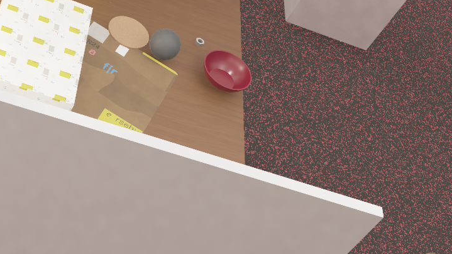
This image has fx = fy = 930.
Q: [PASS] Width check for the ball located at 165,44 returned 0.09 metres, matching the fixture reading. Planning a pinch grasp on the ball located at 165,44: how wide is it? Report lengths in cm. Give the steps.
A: Real size = 9.0 cm (as stated)
No estimate is needed, so the answer is 9.0 cm.
